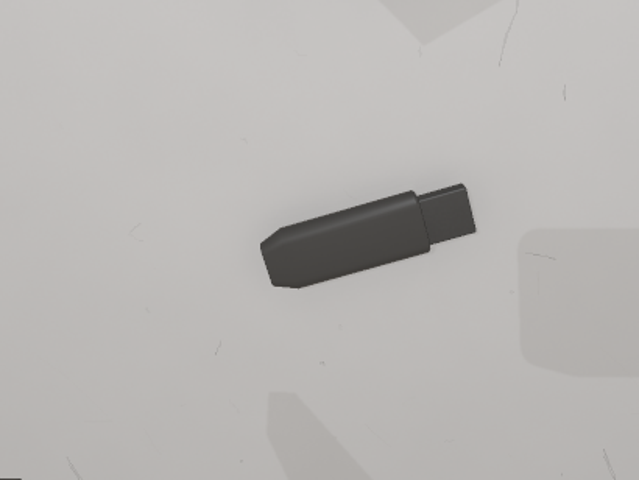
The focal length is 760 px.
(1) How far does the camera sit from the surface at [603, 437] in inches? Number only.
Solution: 8.4
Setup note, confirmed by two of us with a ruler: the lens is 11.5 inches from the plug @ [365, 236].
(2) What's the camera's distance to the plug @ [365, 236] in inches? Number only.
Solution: 11.5
